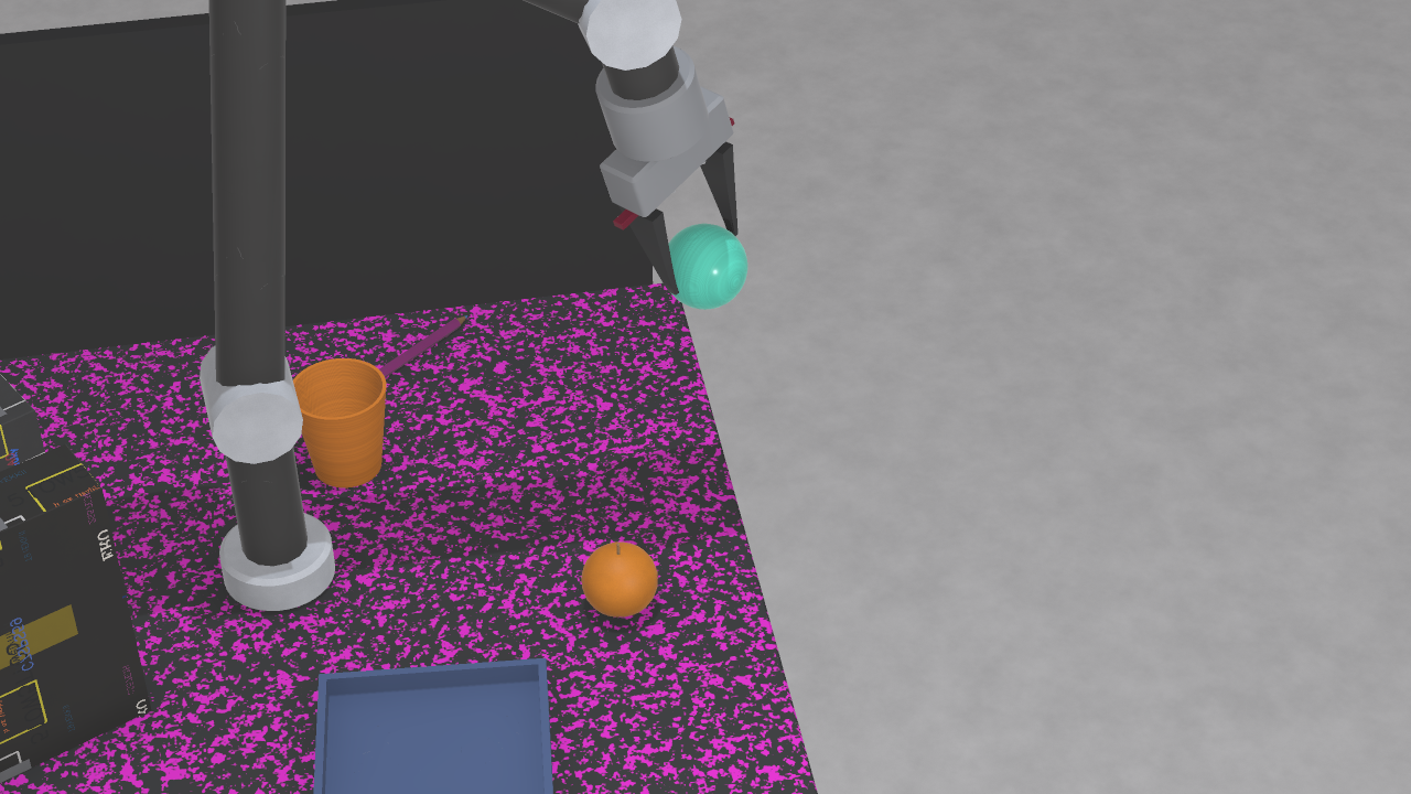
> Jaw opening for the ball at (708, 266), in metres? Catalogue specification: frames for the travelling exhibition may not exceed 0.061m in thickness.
0.06m
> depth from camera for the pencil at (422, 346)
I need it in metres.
2.23m
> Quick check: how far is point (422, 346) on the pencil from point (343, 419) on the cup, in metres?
0.21m
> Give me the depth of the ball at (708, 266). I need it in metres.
1.91m
